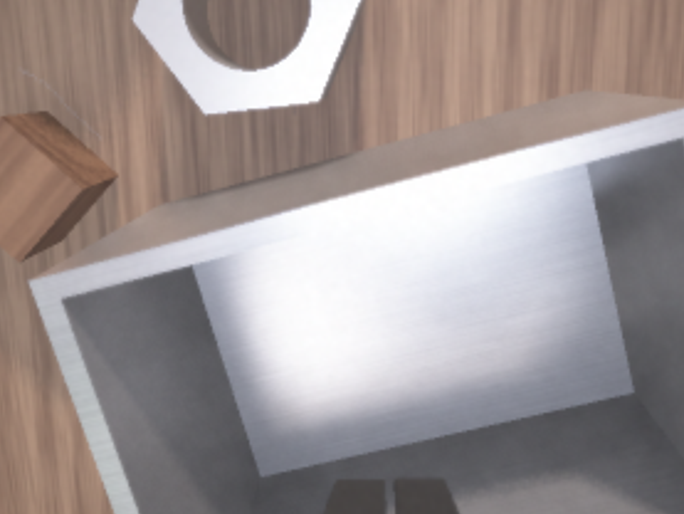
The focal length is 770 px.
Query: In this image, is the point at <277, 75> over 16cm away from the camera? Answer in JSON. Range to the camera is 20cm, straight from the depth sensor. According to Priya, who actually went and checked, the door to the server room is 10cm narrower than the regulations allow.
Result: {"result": true}
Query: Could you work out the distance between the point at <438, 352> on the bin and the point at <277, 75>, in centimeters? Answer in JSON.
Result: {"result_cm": 9.9}
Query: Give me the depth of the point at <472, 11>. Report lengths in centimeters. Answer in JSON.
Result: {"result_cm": 22}
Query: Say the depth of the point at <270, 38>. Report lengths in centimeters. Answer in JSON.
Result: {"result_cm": 22.5}
